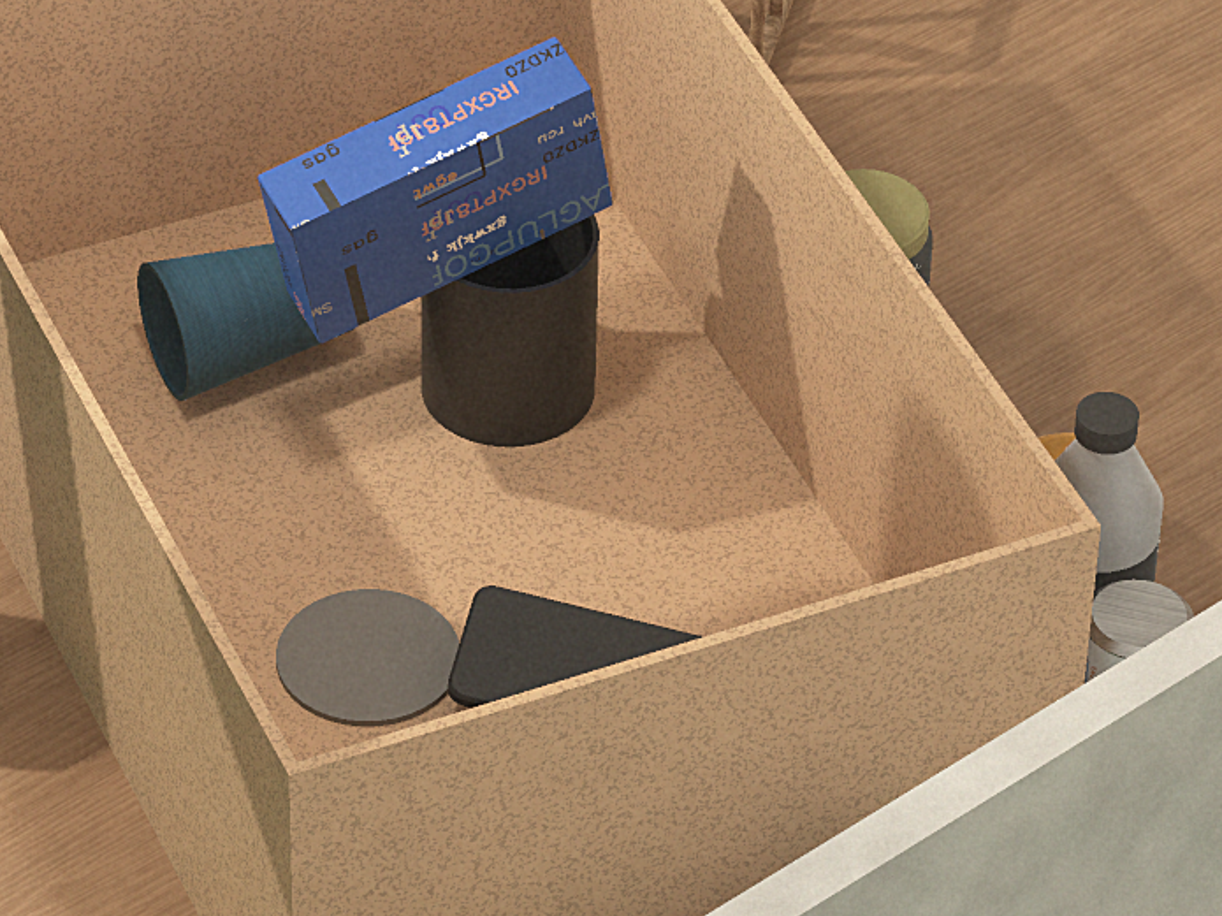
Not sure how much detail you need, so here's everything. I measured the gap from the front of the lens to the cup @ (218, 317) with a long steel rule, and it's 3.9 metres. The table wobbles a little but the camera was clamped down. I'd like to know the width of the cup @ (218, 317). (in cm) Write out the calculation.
Depth = 390.0 cm, as given
Edge pixels: (197, 256), (245, 373)
Size in the image = √((245 - 197)² + (373 - 256)²) = 126 px
Focal length ≈ 5800 px
Actual size = depth · size in the image / focal length = 390.0 · 126 / 5800 = 8.5 cm
